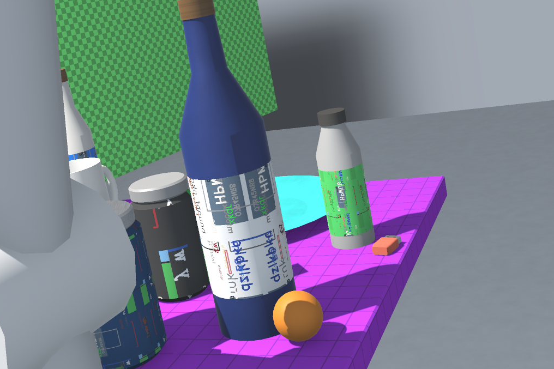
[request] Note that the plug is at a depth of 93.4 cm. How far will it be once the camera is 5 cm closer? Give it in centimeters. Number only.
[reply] 88.4
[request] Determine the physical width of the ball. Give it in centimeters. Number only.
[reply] 4.6
